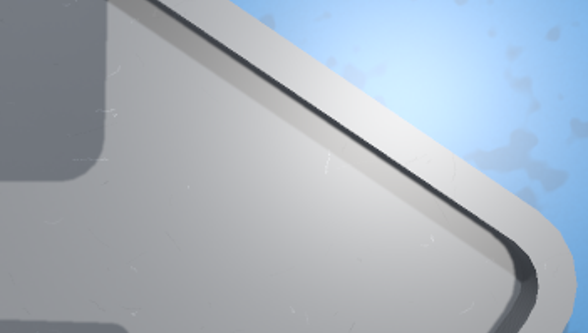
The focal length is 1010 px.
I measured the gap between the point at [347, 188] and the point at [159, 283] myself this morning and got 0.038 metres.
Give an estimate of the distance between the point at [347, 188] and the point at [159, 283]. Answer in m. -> 0.038 metres
